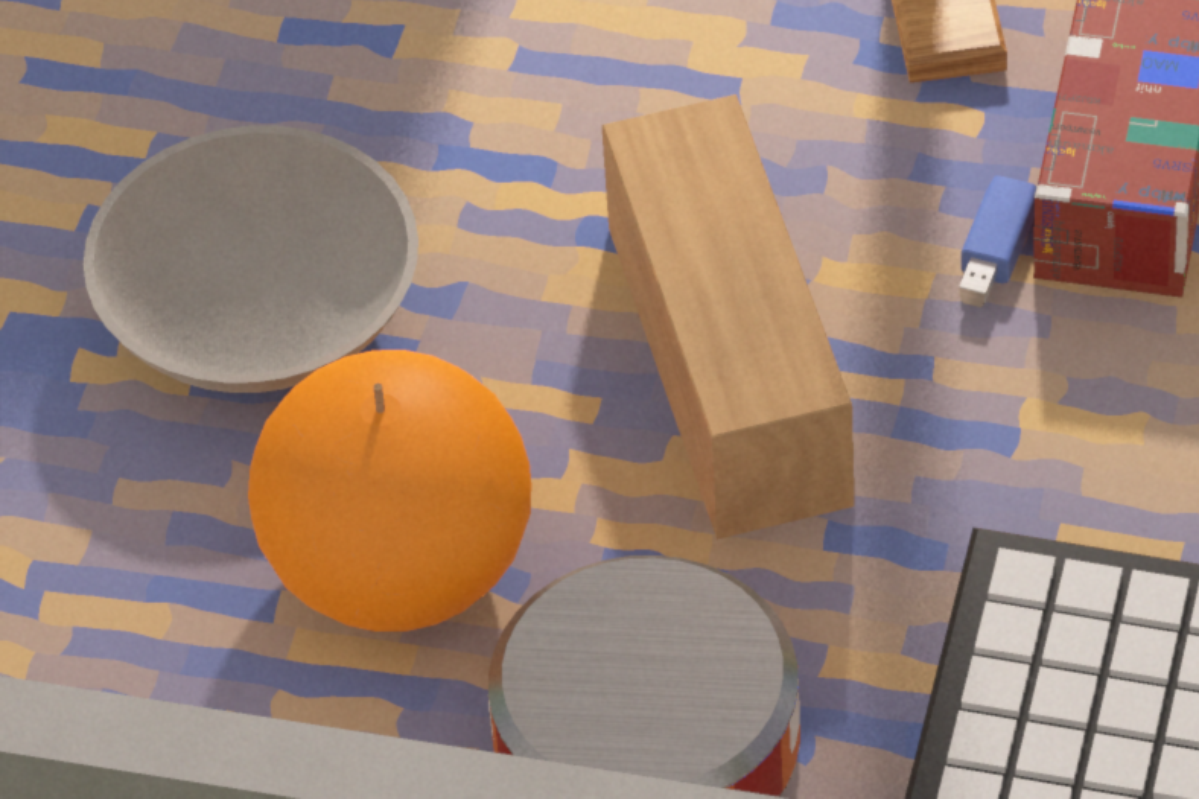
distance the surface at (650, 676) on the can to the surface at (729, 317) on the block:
0.4 ft
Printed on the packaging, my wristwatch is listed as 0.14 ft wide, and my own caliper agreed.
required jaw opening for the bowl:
0.3 ft
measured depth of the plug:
5.7 ft
